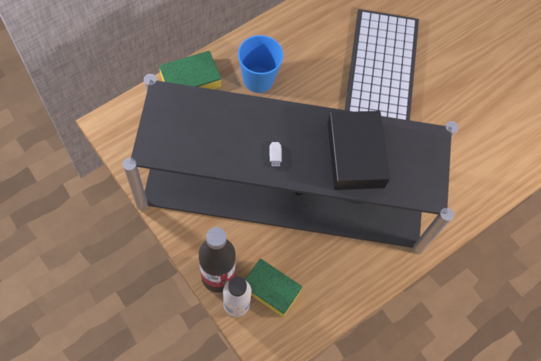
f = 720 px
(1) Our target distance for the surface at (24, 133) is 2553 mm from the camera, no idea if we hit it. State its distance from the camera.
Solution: 2183 mm.
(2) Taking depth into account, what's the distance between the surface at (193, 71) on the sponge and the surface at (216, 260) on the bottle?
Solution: 445 mm.
